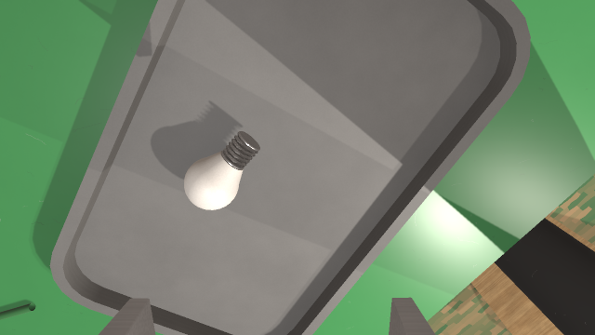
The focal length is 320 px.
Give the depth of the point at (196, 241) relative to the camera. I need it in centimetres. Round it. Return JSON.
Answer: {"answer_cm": 23}
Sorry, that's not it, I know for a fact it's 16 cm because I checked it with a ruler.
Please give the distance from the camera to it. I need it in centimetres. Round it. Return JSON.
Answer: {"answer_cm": 16}
